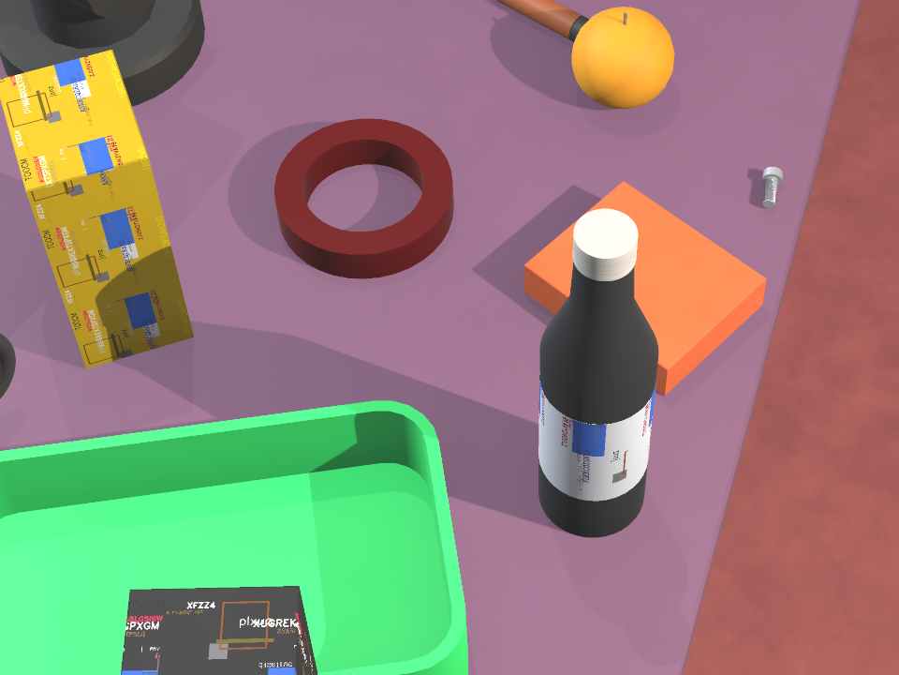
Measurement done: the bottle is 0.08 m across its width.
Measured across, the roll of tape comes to 0.15 m.
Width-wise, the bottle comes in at 0.08 m.
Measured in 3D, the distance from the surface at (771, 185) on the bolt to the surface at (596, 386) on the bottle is 0.42 m.
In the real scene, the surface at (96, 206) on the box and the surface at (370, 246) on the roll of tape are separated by 0.26 m, point to point.
